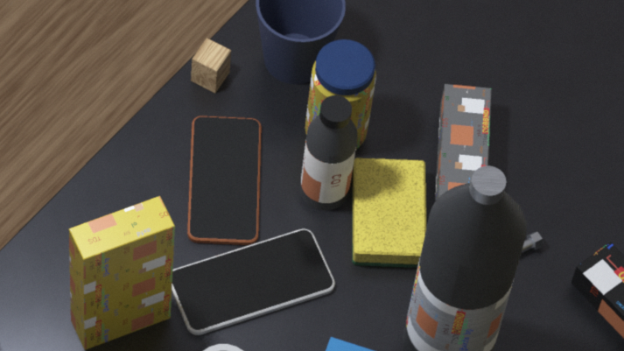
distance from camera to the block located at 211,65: 2.66 metres
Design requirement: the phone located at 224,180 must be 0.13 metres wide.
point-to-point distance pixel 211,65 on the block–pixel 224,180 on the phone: 0.12 metres
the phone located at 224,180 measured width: 0.07 metres
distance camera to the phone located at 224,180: 2.64 metres
